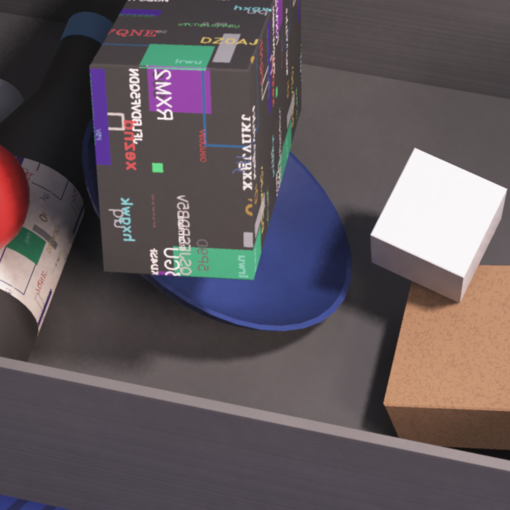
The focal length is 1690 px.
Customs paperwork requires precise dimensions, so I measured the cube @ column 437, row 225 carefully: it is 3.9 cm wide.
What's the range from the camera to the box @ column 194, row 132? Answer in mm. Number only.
533
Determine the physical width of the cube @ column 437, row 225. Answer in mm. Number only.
39
